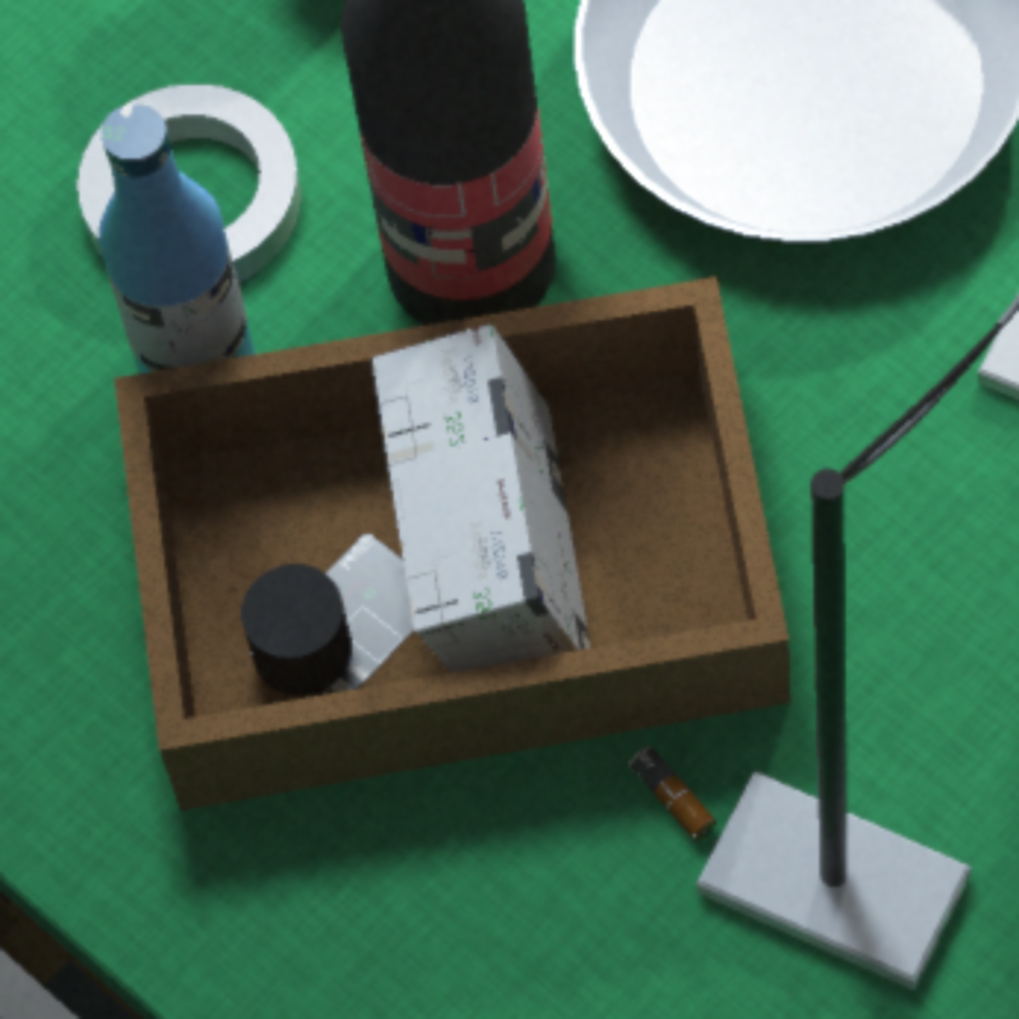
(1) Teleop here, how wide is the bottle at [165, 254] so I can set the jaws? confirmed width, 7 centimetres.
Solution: 7 centimetres
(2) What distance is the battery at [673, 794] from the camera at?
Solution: Roughly 257 centimetres
